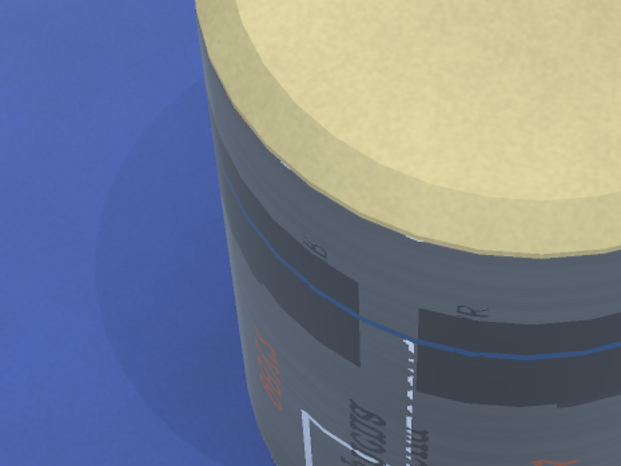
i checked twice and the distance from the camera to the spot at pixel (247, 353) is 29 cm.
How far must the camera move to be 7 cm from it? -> 22 cm.
